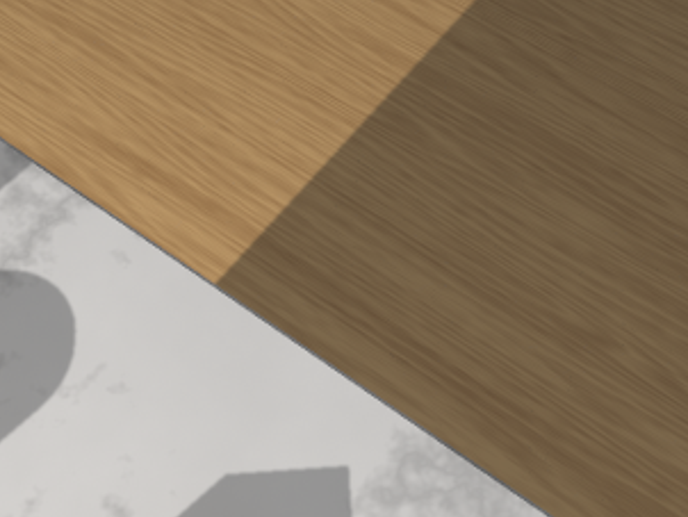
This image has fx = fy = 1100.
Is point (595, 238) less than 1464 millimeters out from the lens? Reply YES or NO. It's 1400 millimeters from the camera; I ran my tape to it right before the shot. YES
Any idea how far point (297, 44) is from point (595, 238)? ~508 millimeters
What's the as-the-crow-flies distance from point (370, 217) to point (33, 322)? ~1034 millimeters
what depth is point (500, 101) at ~1514 millimeters
